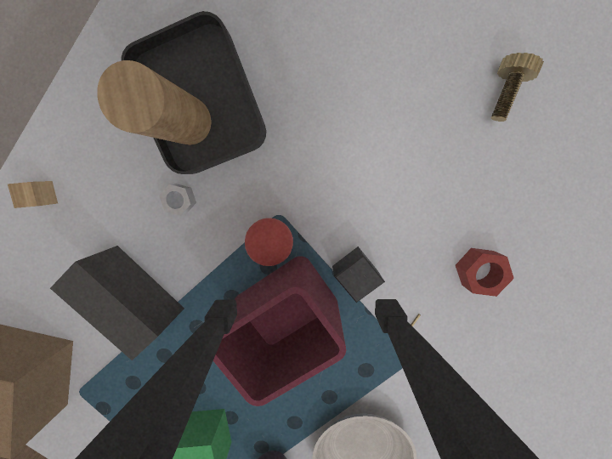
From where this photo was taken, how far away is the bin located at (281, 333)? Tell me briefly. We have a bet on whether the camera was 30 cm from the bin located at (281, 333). The z-distance from the camera to the bin located at (281, 333) is 29.8 cm.
